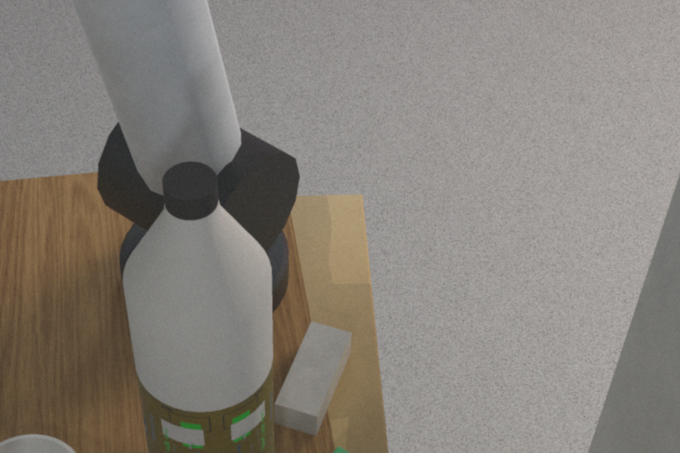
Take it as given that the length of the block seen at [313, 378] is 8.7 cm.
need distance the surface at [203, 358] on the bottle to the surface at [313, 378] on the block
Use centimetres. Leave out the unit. 22.9
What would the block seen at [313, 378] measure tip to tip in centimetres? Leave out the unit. 8.7
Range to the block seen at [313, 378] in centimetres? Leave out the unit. 93.6
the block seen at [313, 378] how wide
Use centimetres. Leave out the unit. 3.7
